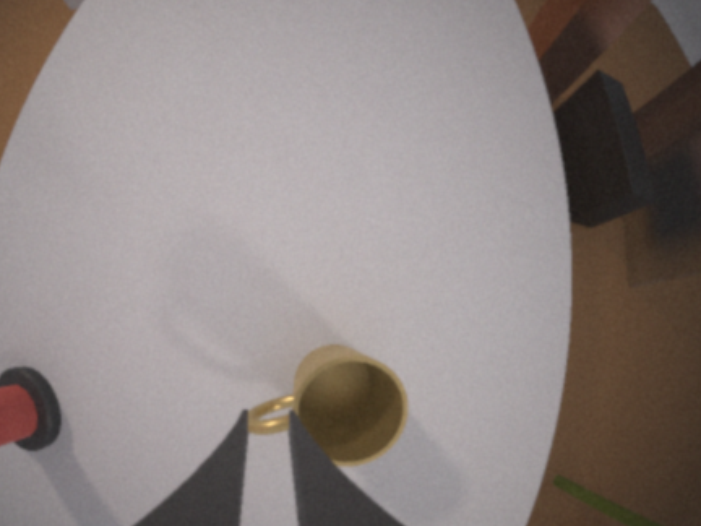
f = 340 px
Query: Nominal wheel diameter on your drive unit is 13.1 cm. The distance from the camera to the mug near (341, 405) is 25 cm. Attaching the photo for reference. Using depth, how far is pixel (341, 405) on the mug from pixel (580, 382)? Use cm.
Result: about 151.3 cm
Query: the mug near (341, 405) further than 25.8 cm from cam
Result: no
